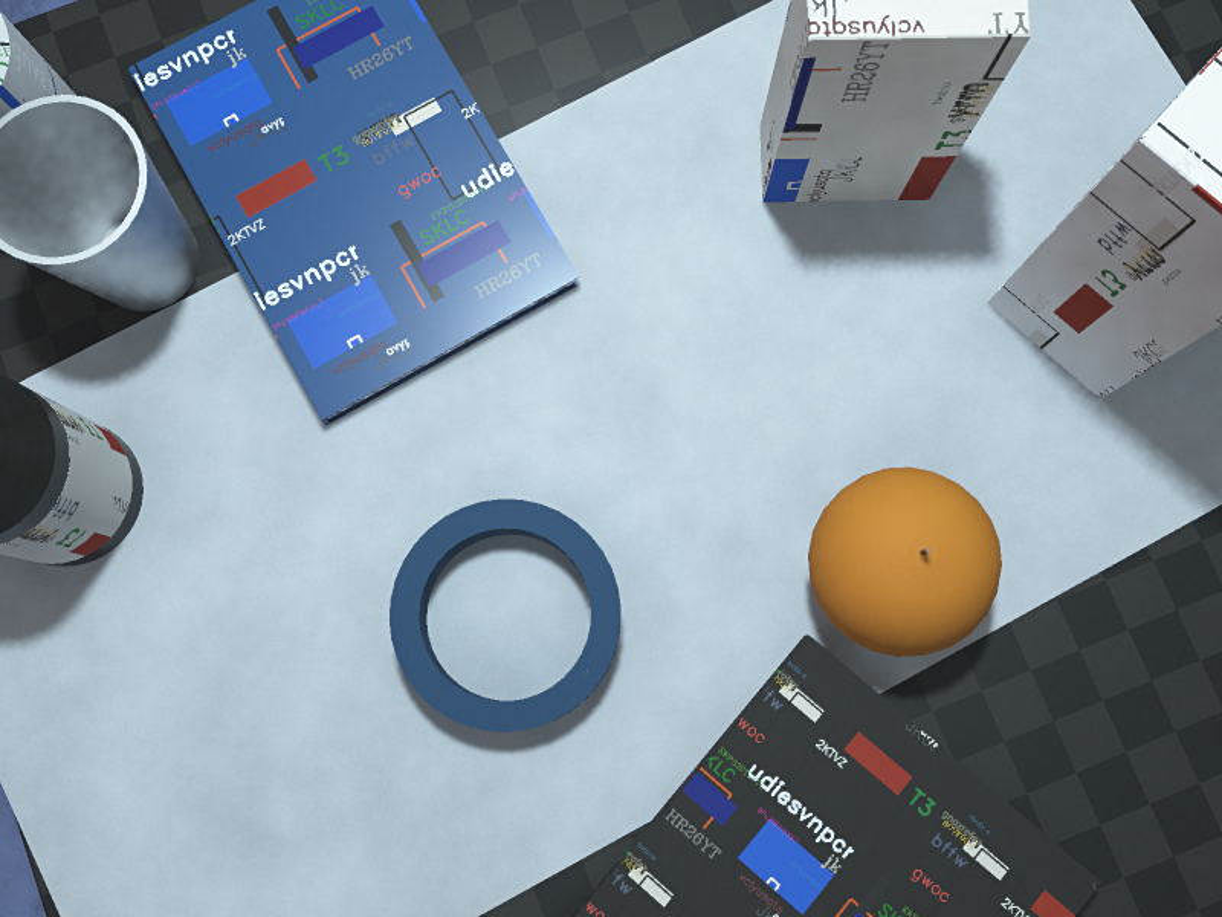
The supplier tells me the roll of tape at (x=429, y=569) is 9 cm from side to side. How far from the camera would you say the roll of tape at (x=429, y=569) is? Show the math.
True size = 9.0 cm (as stated)
Opposite edges: (390, 615), (620, 615)
Size in pixels = 620 - 390 = 230 px
Focal length: about 1360 px
Depth = focal length * true size / size in pixels = 1360 * 9.0 / 230 = 53.2 cm
